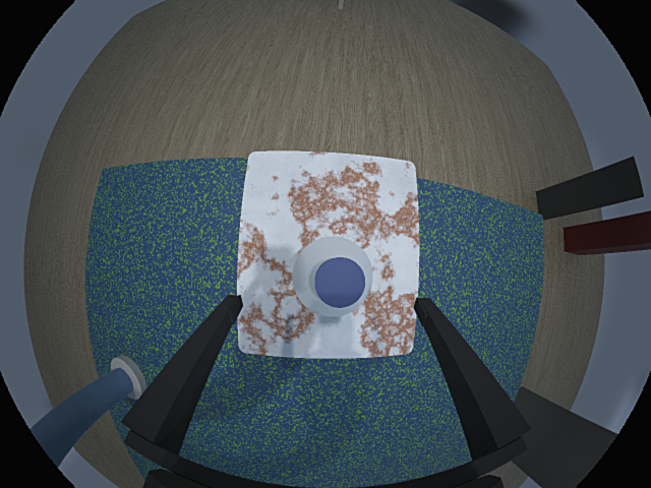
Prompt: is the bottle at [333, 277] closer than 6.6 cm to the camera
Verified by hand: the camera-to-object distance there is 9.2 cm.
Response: no

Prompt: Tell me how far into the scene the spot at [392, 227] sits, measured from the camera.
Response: 21.2 cm

